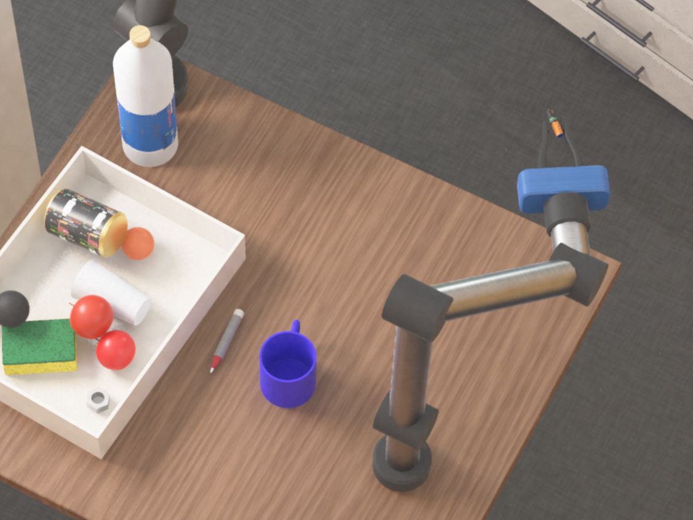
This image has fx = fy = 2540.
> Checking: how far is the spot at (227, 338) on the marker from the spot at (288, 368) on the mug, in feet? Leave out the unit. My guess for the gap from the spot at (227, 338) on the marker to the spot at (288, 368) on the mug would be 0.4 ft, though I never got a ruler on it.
0.3
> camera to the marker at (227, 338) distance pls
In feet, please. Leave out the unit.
12.7
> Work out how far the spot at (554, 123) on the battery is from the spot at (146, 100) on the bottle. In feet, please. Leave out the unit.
2.1
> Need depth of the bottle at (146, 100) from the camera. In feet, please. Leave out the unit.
12.6
